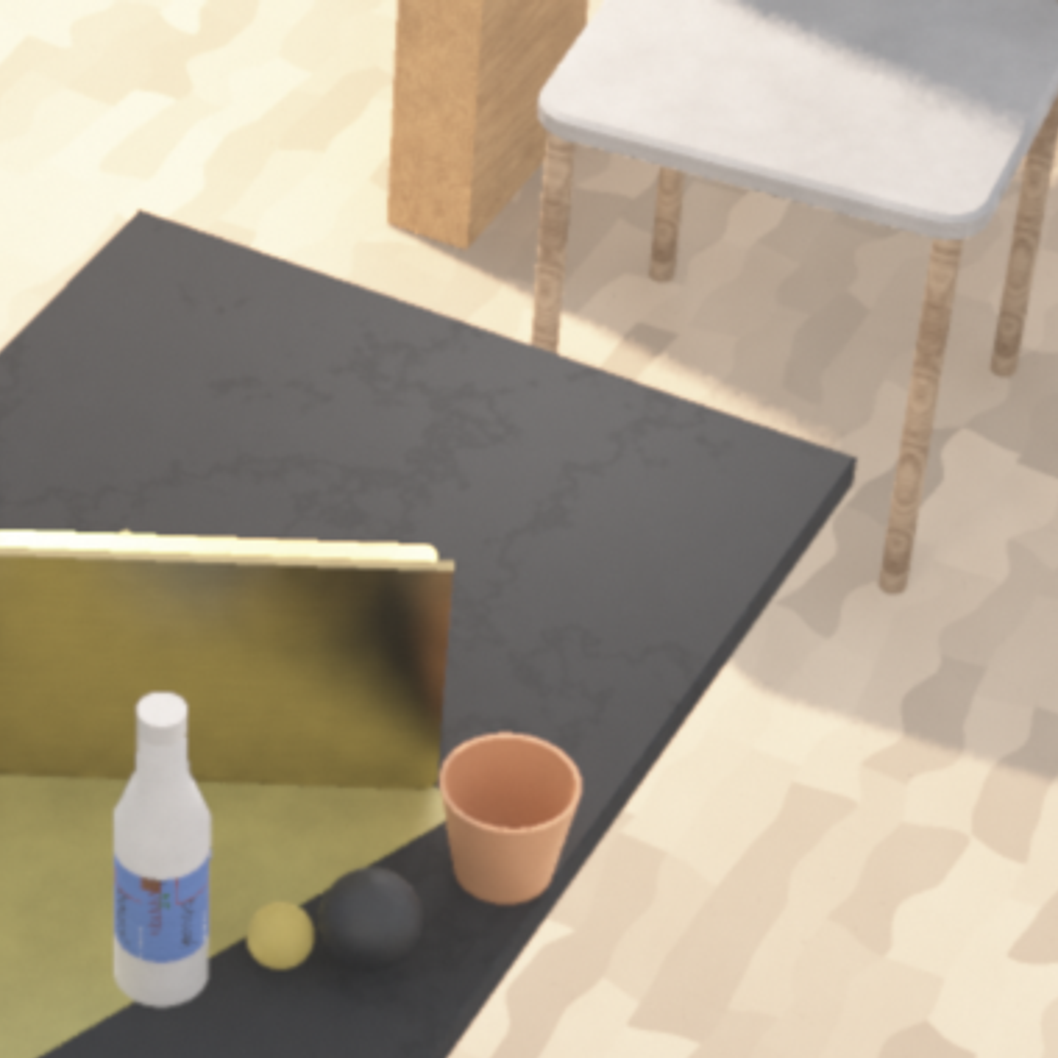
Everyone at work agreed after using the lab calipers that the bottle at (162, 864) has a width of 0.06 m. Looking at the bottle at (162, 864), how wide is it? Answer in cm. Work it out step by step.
Real span = 6.0 cm (given)
Answer: 6.0 cm
